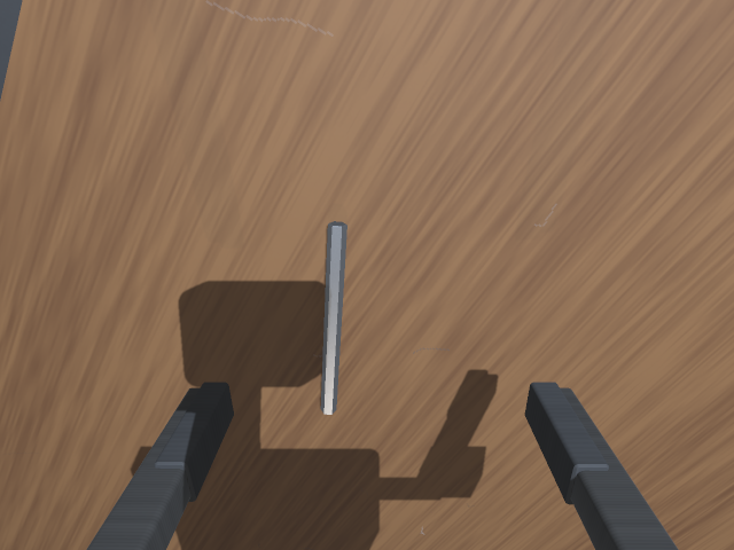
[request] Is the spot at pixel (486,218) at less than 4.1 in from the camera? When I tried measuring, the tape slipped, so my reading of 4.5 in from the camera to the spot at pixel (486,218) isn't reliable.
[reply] no
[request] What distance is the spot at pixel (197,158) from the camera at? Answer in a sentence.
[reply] The depth of the spot at pixel (197,158) is 5.2 in.
